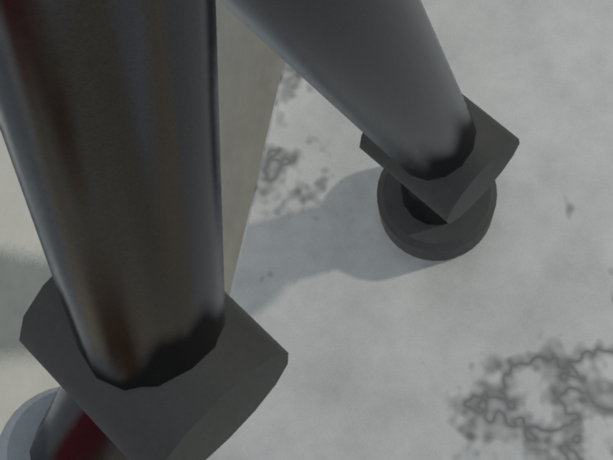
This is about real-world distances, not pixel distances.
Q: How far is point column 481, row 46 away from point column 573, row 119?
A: 0.08 m
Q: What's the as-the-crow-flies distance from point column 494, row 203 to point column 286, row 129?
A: 0.153 m
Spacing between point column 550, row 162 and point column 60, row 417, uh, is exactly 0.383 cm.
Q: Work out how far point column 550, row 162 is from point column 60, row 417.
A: I think there's been a mix-up: it looks like 0.383 m, not 0.383 cm.
